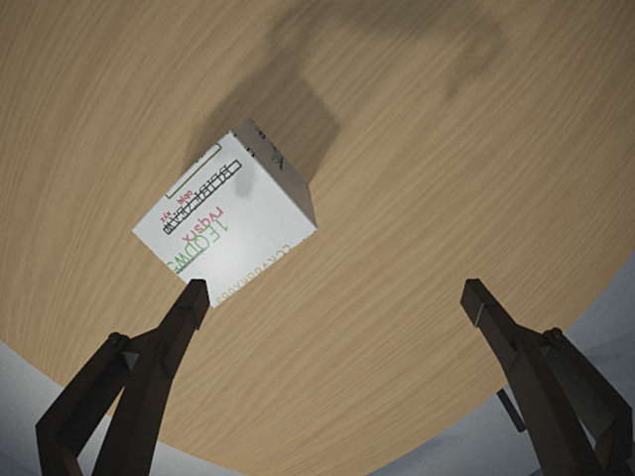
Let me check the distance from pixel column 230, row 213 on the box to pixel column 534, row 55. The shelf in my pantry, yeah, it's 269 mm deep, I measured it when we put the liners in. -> 301 mm.
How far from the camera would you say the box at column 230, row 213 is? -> 173 mm.
